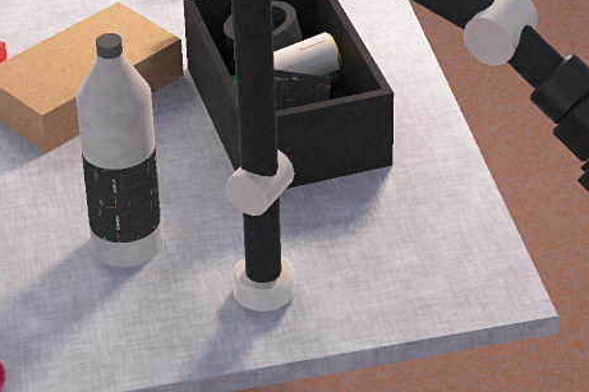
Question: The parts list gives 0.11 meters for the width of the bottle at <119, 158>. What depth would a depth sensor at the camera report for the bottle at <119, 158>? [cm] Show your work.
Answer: Actual size = 11.0 cm (from the question)
Opposite edges: (81, 152), (155, 147)
Apparent size = sqrt((155 - 81)^2 + (152 - 147)^2) = 74 px
Focal length: about 1880 px
Depth = focal length * actual size / apparent size = 1880 * 11.0 / 74 = 279.5 cm
